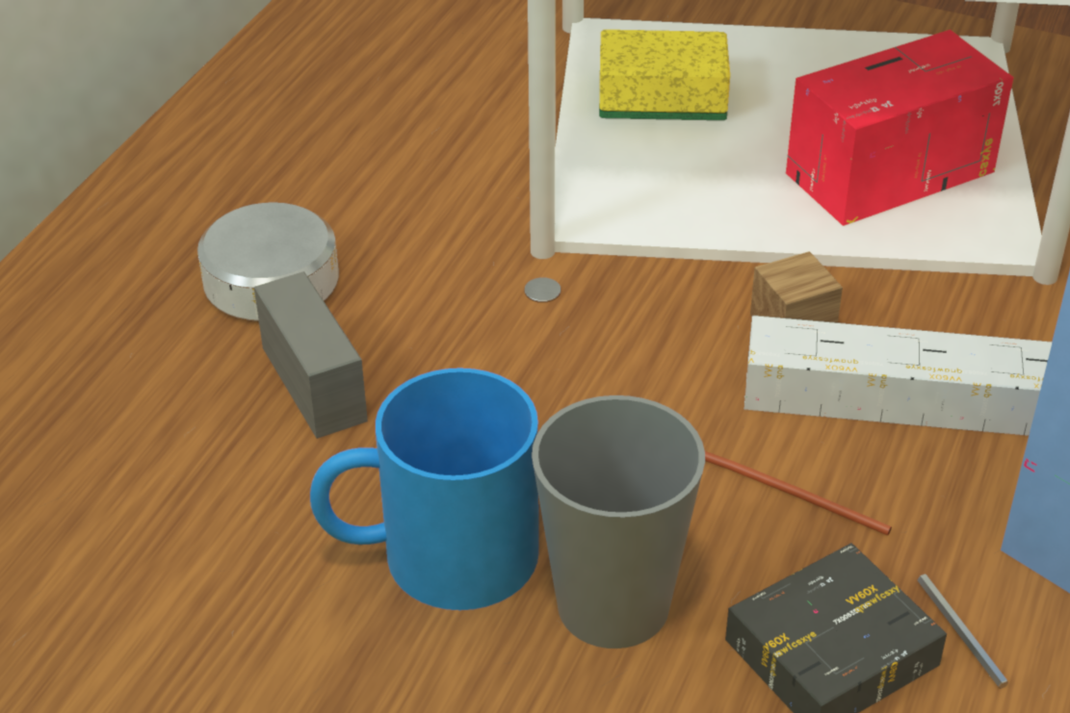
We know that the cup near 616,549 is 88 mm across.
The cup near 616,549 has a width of 88 mm.
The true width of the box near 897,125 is 120 mm.
